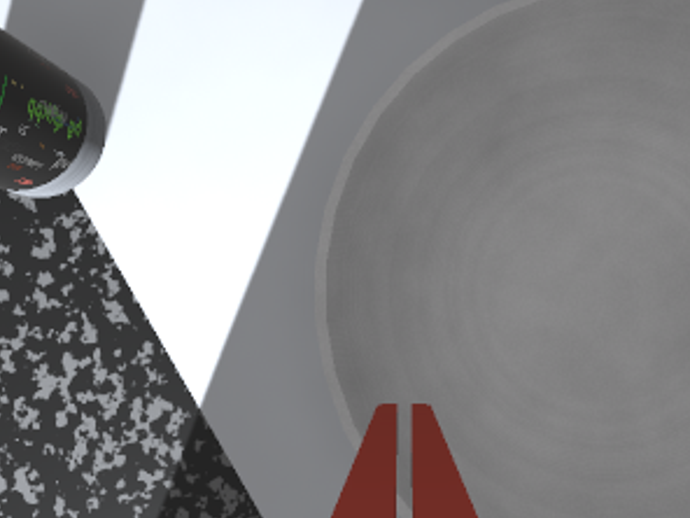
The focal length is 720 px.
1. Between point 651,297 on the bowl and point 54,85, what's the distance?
19.8 cm
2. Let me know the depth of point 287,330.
24.4 cm
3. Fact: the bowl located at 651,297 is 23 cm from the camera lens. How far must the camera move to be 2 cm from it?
21 cm
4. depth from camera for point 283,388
24.3 cm
